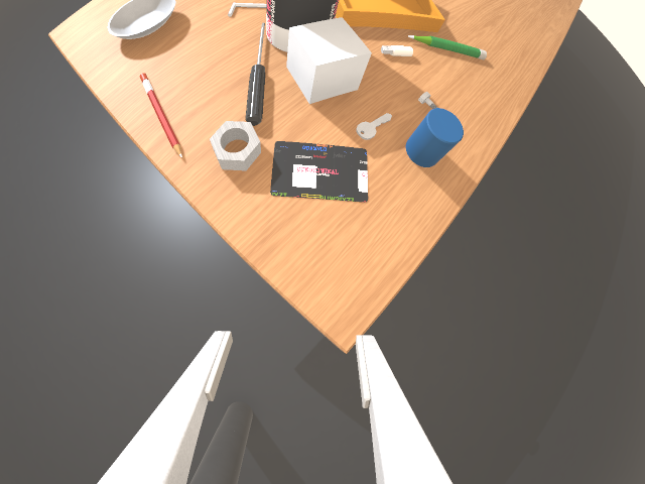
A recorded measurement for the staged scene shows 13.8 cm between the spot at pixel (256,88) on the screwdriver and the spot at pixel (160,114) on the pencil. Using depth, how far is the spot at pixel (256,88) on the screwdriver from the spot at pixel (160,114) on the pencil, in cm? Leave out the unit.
13.8
